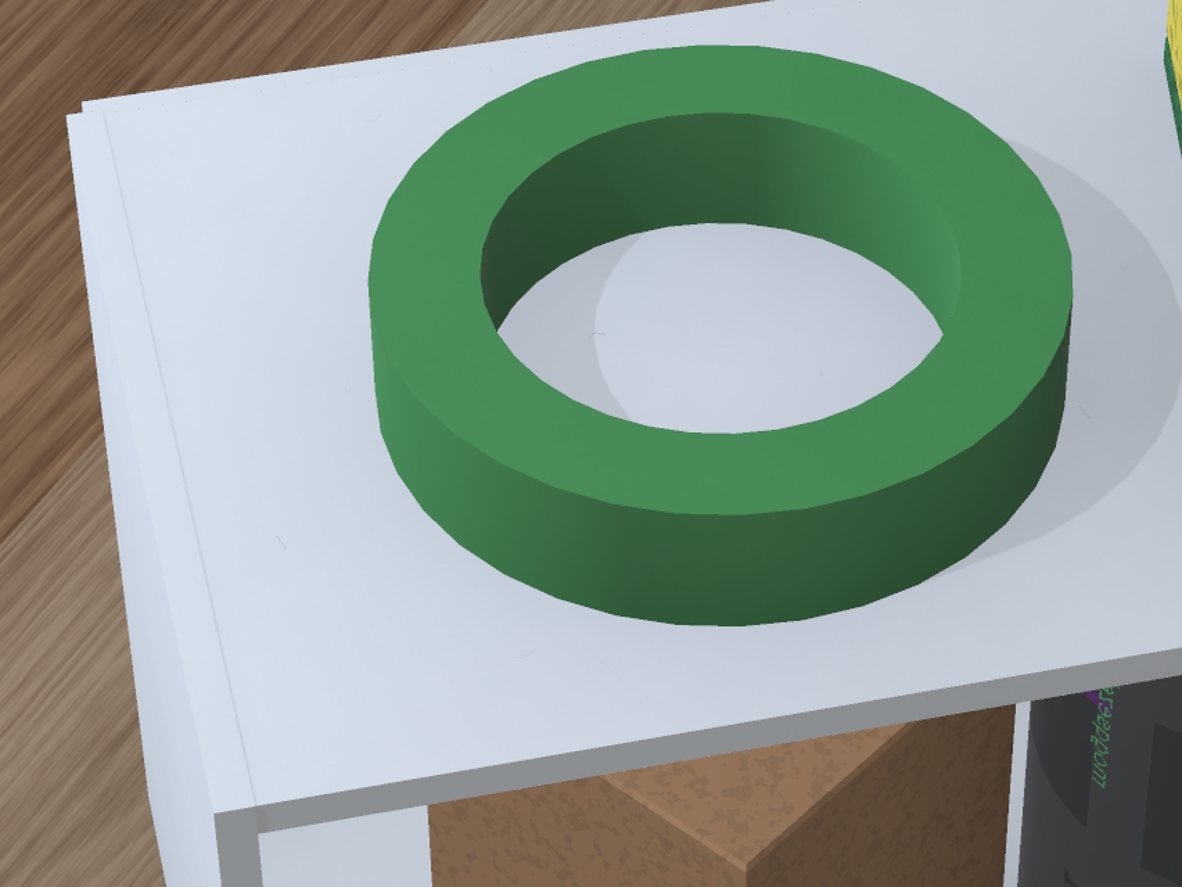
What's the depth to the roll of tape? about 703 mm
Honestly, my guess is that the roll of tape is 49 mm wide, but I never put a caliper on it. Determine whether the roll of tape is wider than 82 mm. yes
